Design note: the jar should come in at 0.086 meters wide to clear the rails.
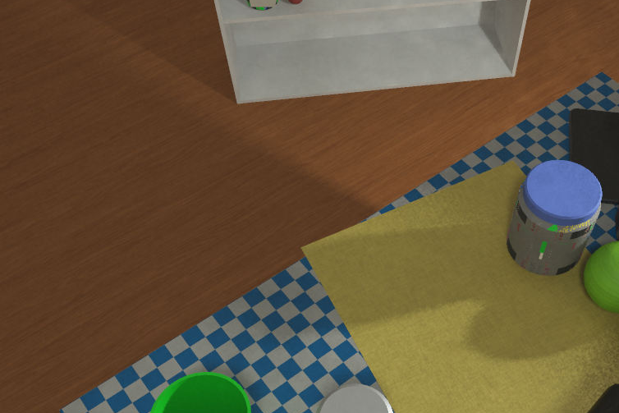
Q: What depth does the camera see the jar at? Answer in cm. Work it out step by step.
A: Real span ≈ 8.4 cm
Edge pixels: (515, 205), (592, 230)
Span in pixels = √((592 - 515)² + (230 - 205)²) = 81 px
Focal length ≈ 700 px
Depth = focal length × real span / span in pixels = 700 × 8.4 / 81 = 72.6 cm
